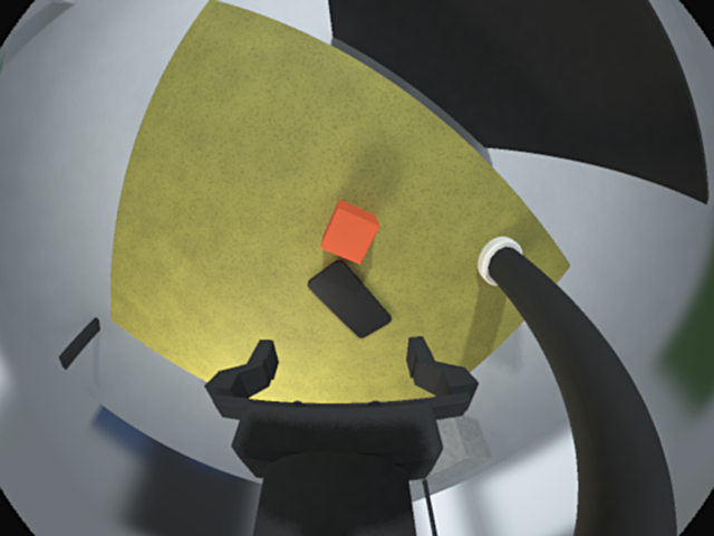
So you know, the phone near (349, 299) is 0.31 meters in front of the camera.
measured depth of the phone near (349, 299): 0.31 meters
